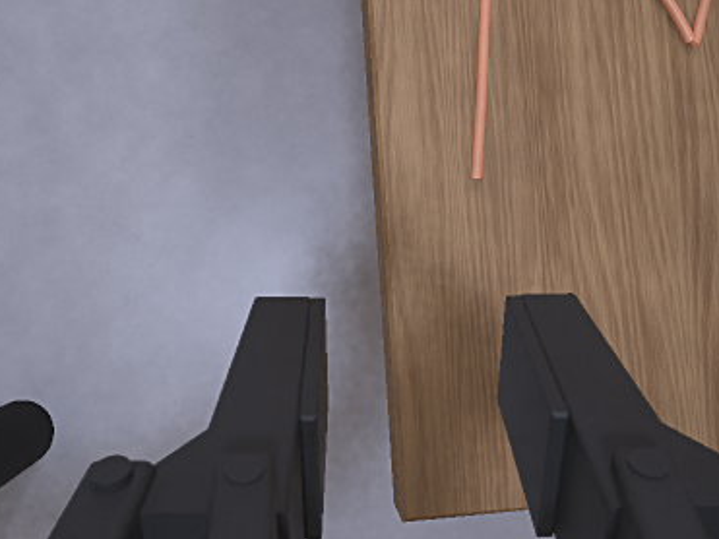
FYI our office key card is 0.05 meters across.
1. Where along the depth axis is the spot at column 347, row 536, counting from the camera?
Depth: 1.06 meters.
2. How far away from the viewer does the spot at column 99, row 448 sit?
I'd estimate 1.03 meters.
